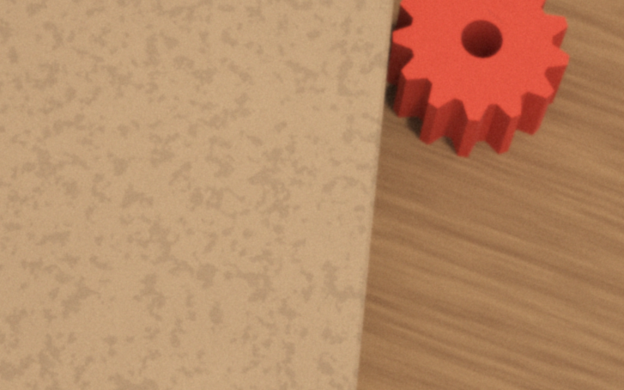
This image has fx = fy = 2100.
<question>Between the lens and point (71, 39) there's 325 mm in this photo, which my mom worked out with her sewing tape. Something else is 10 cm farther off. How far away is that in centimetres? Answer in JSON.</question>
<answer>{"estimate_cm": 42.5}</answer>
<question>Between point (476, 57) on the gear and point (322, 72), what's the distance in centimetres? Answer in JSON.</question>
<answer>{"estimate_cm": 2.6}</answer>
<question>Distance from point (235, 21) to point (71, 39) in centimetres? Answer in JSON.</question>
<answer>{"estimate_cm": 2.5}</answer>
